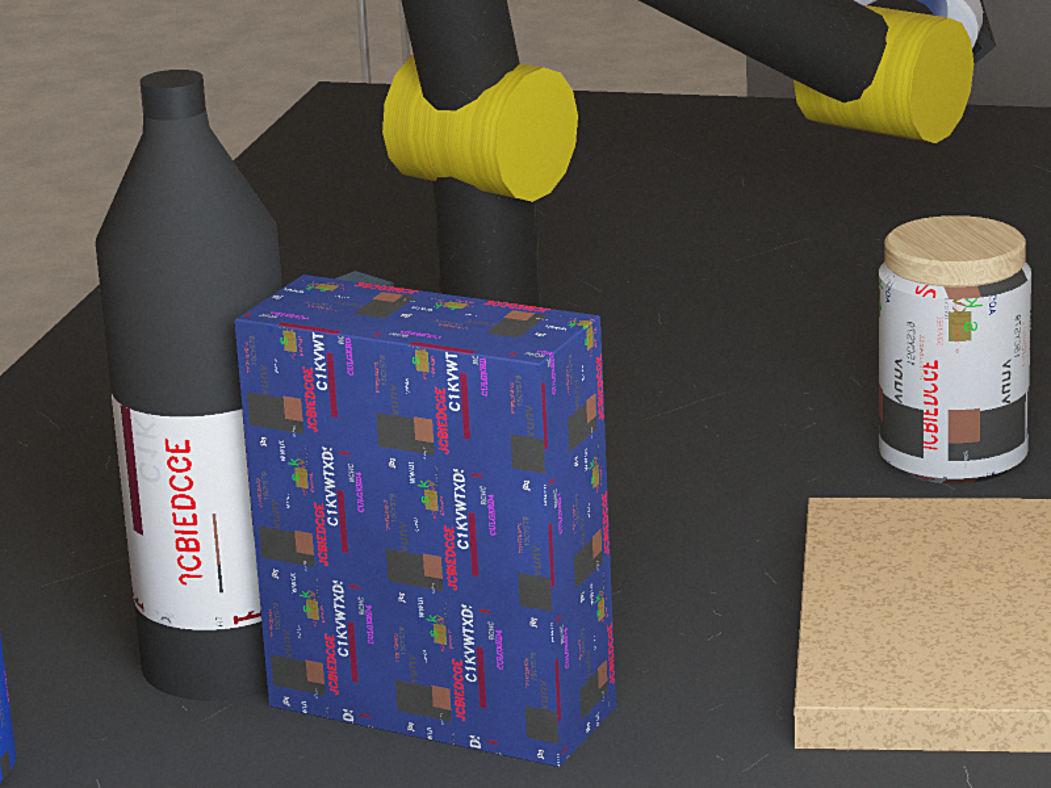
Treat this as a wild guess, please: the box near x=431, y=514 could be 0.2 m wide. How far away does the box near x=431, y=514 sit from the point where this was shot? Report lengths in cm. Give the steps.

Physical span ≈ 17.3 cm
Opposite edges: (254, 527), (607, 513)
Span in the image = √((607 - 254)² + (527 - 513)²) = 353 px
Focal length ≈ 3060 px
Distance = focal length · physical span / span in the image = 3060 · 17.3 / 353 = 150.0 cm
